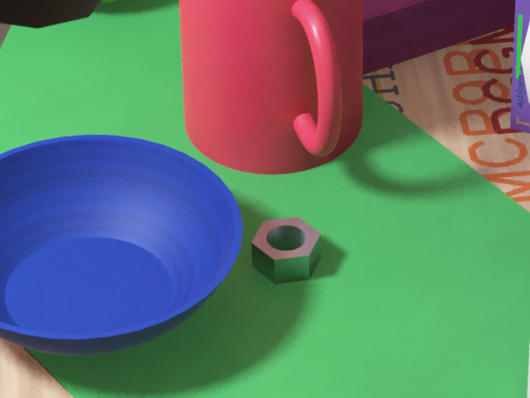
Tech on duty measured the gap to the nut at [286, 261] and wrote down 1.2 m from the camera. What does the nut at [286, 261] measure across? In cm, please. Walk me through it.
Distance = 120.0 cm, as given
Edges: (251, 252), (320, 248)
Span in pixels = √((320 − 251)² + (252 − 248)²) = 69 px
Focal length ≈ 2920 px
Physical span = distance × span in pixels ÷ focal length = 120.0 × 69 ÷ 2920 = 2.8 cm
